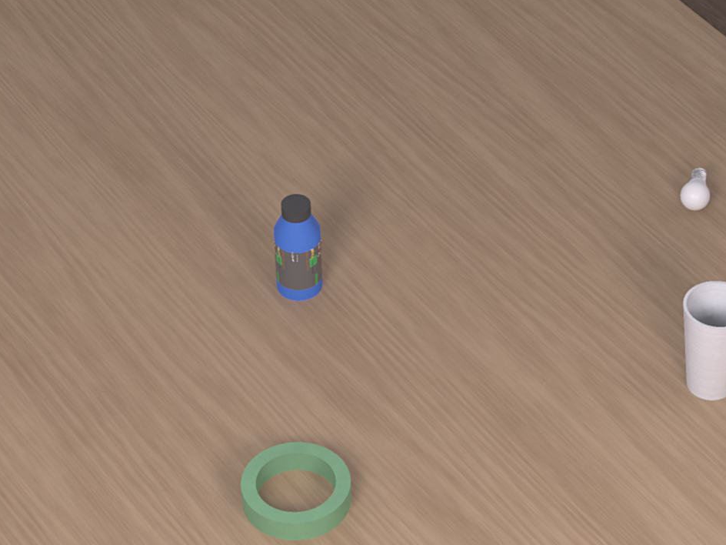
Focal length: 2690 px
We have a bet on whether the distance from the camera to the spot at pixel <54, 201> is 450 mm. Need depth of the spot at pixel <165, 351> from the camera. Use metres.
2.71 meters
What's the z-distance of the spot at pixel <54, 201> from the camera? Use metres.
2.88 meters
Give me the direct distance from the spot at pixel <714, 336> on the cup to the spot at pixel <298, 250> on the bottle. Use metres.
0.43 meters
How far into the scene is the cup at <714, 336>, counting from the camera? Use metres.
2.58 meters
